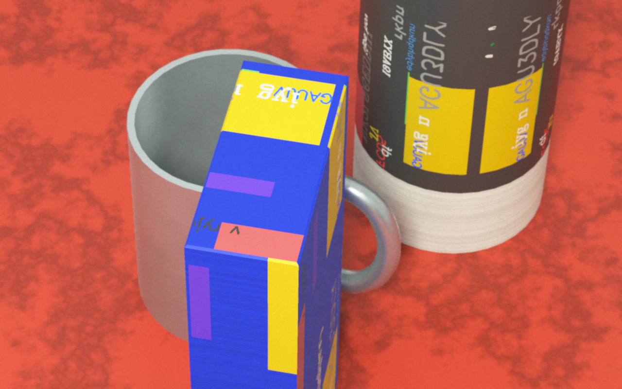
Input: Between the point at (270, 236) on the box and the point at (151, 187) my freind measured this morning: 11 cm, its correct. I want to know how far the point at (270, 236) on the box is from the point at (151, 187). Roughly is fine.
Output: 11 cm
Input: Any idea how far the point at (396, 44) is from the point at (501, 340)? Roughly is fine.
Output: 10 cm
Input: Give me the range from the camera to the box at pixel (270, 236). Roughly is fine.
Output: 50 cm
